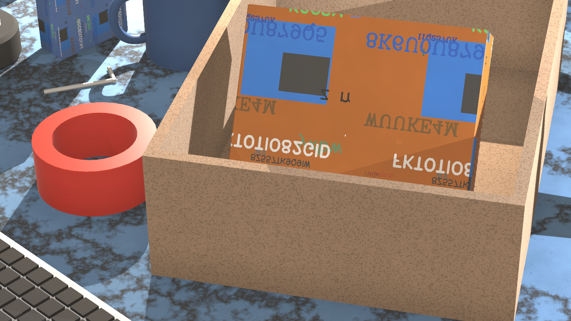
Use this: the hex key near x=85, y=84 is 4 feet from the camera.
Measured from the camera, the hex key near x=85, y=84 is 4 feet away.
